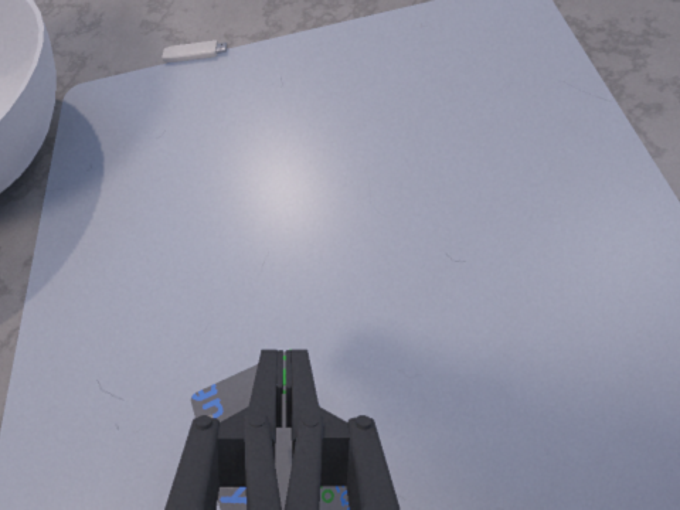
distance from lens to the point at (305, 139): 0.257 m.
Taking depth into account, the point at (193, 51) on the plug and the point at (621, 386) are 0.311 m apart.
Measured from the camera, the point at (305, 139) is 0.257 m away.
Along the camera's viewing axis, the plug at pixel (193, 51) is 0.295 m out.
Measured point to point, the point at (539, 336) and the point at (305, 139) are 0.161 m apart.
